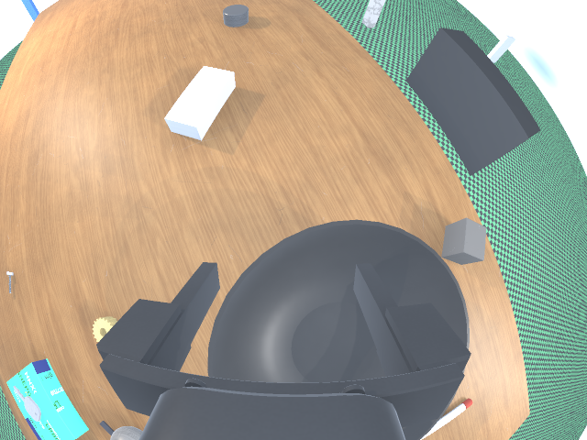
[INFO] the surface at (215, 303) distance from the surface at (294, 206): 0.111 metres
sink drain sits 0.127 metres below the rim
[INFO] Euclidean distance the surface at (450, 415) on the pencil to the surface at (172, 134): 0.433 metres
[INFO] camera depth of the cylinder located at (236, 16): 0.272 metres
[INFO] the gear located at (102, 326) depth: 0.164 metres
